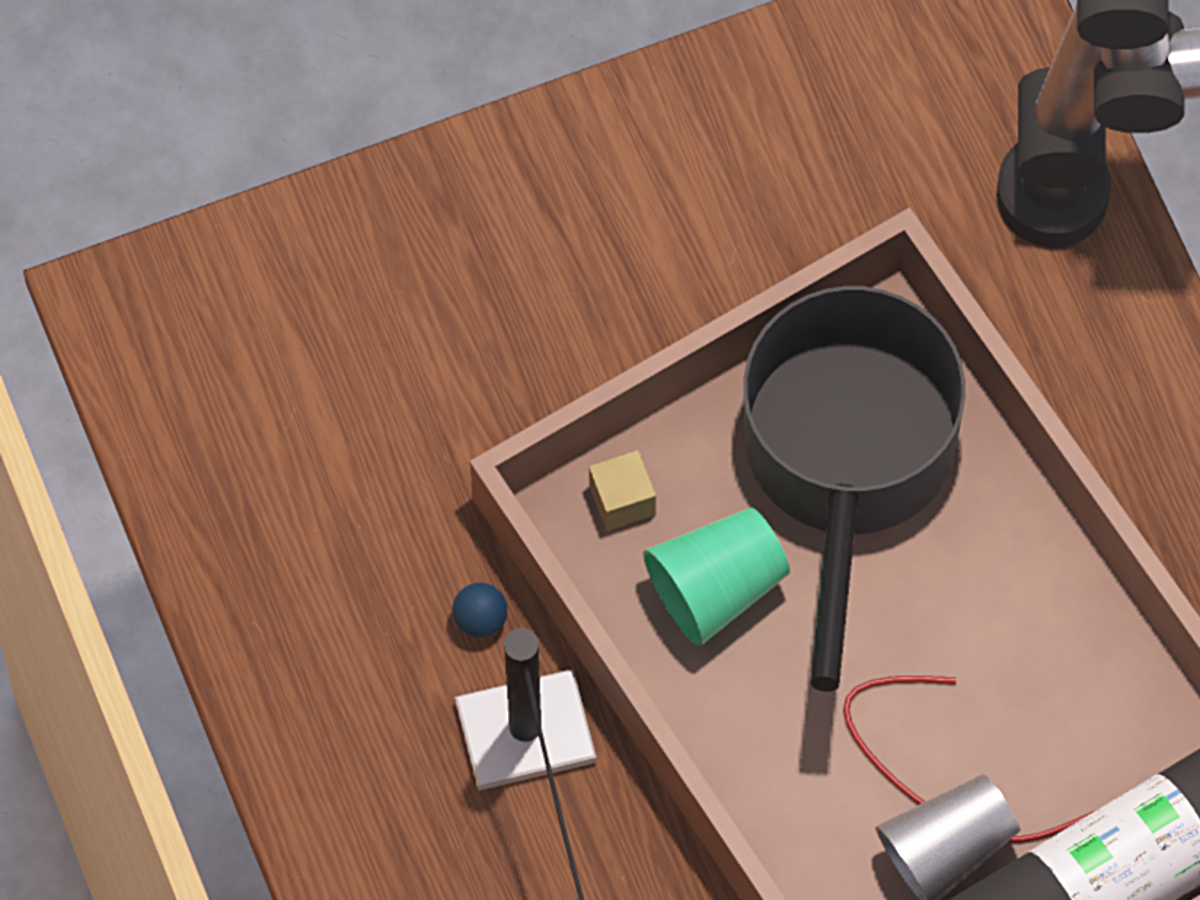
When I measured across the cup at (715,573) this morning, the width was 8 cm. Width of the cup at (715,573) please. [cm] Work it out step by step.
Actual size ≈ 8.0 cm (your figure)
No estimate is needed, so the answer is 8.0 cm.
